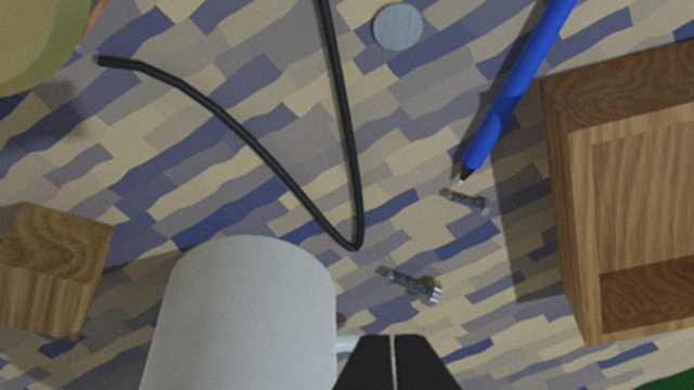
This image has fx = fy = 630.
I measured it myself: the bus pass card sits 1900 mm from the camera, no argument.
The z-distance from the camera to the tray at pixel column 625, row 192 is 297 mm.
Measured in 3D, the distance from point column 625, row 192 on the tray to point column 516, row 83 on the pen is 89 mm.
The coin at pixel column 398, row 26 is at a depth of 244 mm.
